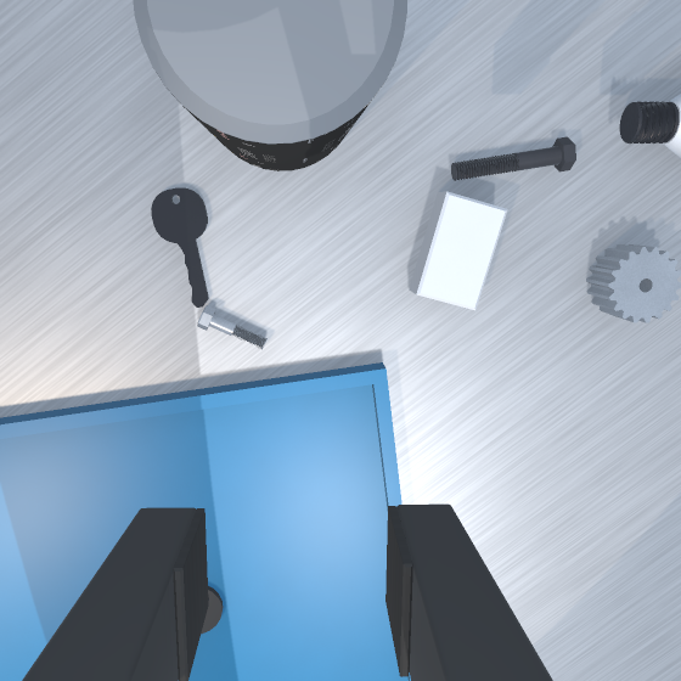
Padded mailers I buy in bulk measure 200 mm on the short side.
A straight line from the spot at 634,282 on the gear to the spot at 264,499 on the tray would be 196 mm long.
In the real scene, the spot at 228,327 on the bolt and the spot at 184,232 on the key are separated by 45 mm, point to point.
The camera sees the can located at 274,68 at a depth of 149 mm.
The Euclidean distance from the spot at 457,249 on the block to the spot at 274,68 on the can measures 136 mm.
